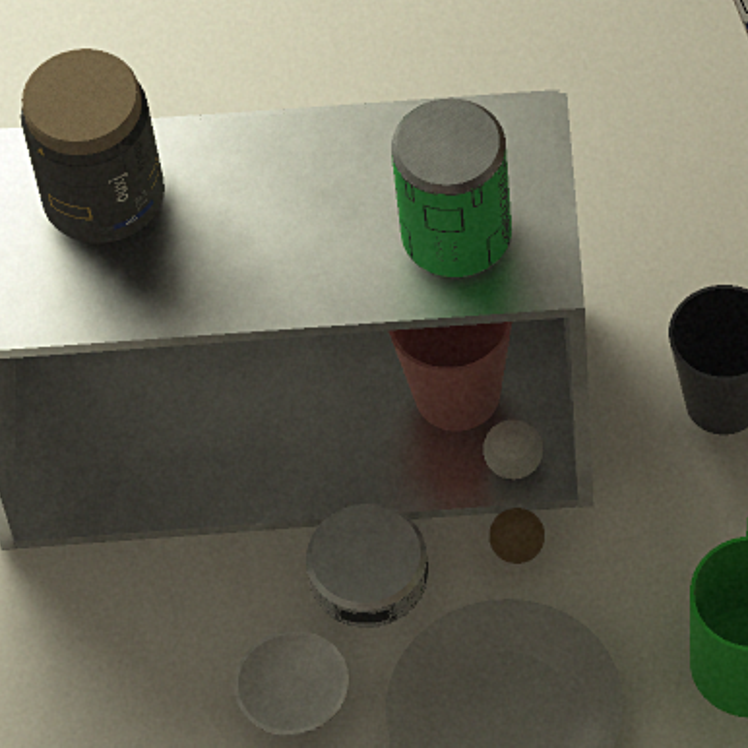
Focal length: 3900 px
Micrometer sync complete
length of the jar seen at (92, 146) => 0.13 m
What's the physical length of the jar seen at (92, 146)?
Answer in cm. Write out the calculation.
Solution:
Actual span = 13.0 cm (from the question)
No estimate is needed, so the answer is 13.0 cm.
